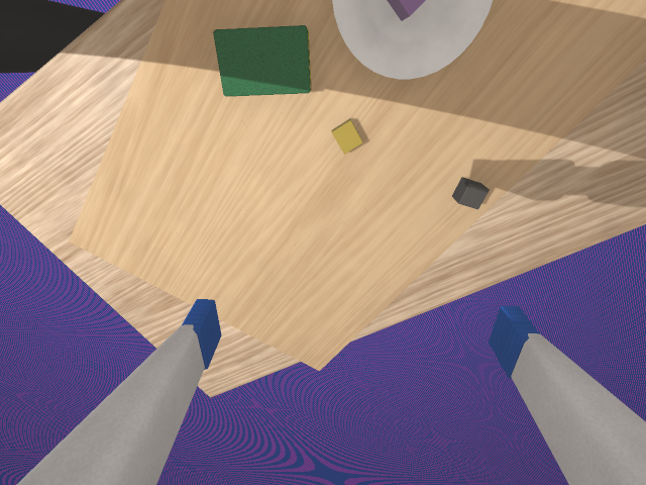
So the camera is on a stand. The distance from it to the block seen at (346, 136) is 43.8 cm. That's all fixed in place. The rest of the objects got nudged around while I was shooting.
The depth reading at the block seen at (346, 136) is 43.8 cm.
